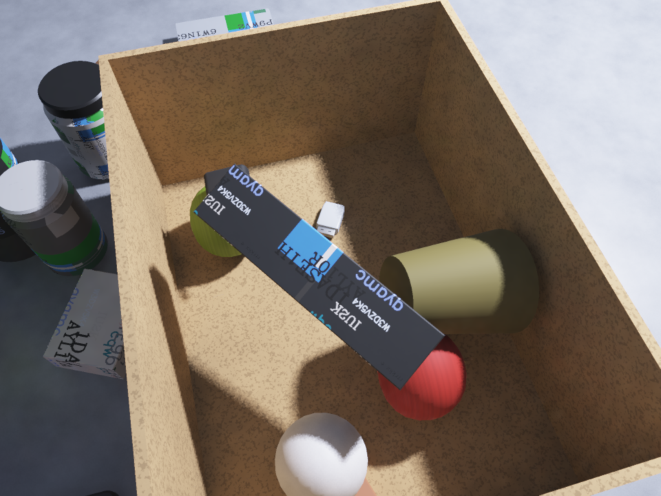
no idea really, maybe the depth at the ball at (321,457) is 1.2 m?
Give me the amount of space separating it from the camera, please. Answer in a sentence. The ball at (321,457) sits 0.366 m from the camera.
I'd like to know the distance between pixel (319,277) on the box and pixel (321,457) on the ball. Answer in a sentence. Measured point to point, pixel (319,277) on the box and pixel (321,457) on the ball are 0.121 m apart.
